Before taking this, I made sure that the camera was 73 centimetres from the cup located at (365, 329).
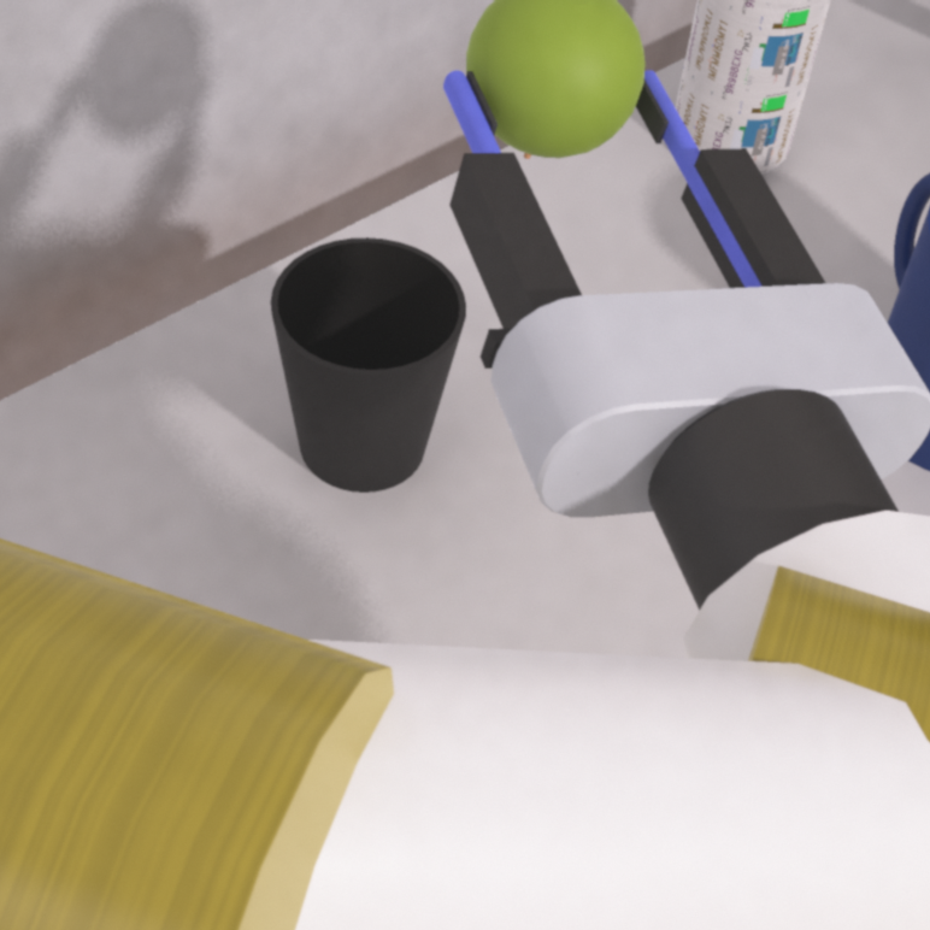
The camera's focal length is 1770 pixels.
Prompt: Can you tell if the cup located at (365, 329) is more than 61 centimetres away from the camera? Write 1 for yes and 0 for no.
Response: 1

